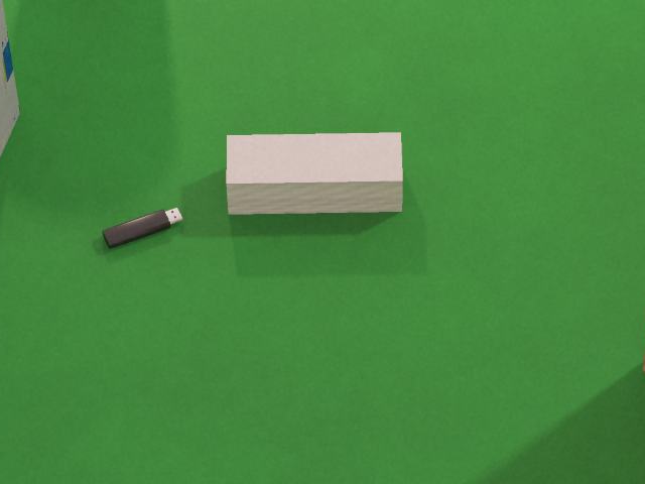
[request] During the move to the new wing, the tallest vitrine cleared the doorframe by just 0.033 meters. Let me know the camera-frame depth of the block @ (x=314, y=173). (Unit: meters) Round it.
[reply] 1.3 meters
